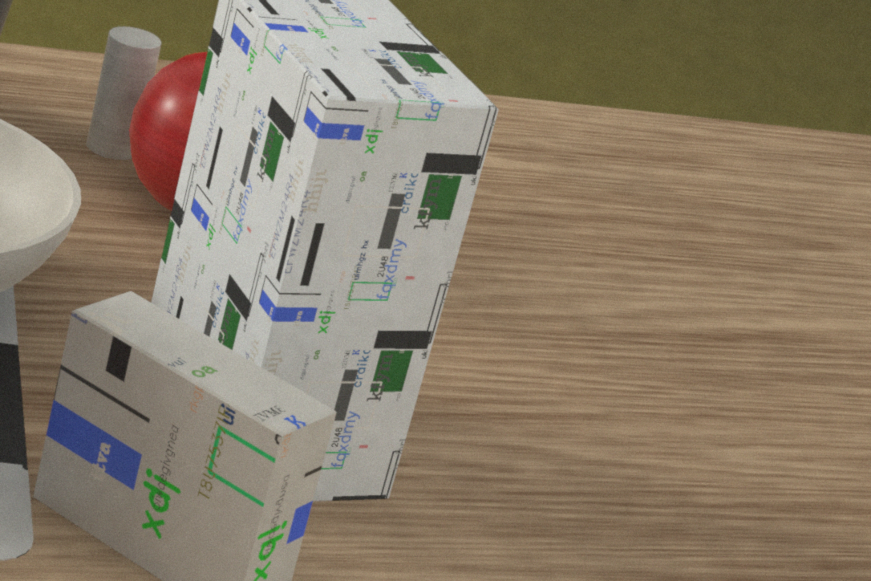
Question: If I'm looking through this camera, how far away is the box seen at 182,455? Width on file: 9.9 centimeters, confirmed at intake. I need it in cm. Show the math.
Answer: Real size ~ 9.9 cm (from the question)
Endpoints: (56, 385), (304, 530)
Size in the image = sqrt((304 - 56)**2 + (530 - 385)**2) = 287 px
Focal length ~ 2420 px
Distance = focal length * real size / size in the image = 2420 * 9.9 / 287 = 83.5 cm
